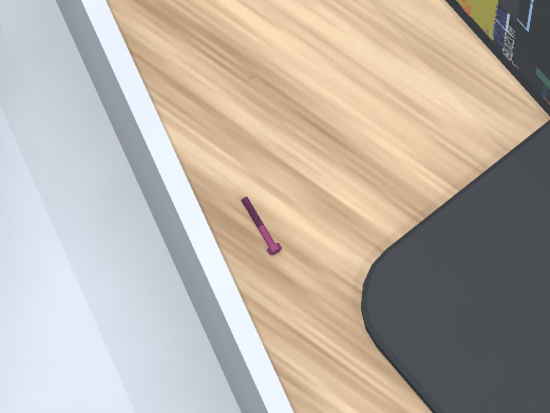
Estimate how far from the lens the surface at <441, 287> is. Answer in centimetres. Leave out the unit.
106.9
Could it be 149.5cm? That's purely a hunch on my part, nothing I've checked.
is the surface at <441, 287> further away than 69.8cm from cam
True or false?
true
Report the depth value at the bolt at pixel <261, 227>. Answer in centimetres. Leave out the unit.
108.4
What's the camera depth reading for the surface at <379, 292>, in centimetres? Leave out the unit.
106.9
